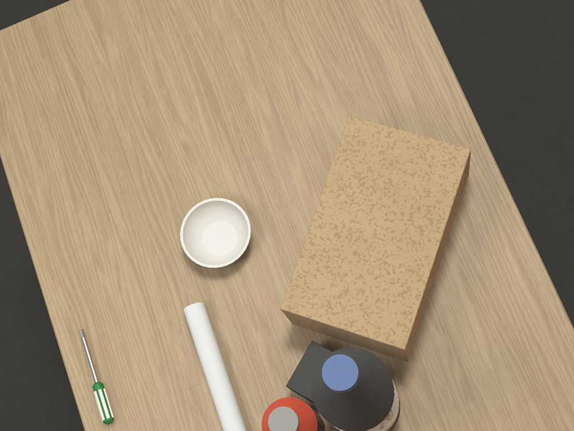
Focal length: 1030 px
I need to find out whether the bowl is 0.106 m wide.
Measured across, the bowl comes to 0.081 m.
